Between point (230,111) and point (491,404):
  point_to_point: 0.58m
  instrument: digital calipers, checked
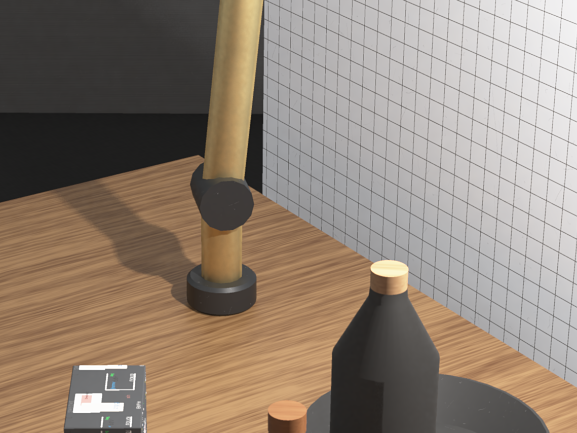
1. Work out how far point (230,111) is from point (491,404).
0.58m
